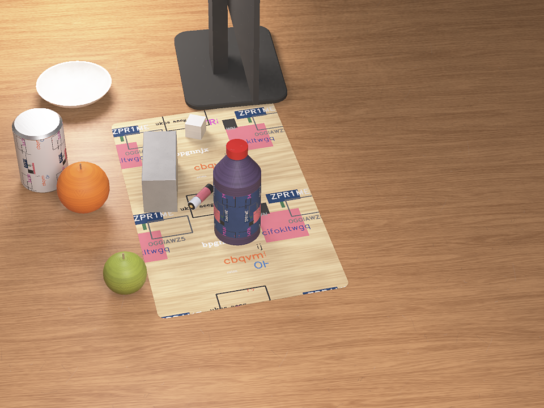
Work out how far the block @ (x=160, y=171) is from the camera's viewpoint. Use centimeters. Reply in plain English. Somewhere near 171 cm.
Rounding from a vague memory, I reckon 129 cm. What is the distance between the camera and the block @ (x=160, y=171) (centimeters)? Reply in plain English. 171 cm from the camera.
